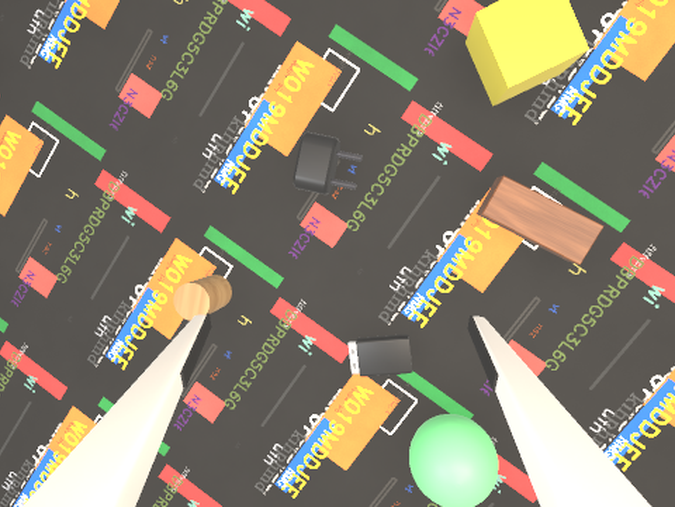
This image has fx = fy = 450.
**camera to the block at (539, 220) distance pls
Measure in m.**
0.278 m.

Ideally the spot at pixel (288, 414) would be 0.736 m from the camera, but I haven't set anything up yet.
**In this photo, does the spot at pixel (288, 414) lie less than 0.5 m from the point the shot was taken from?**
Yes.

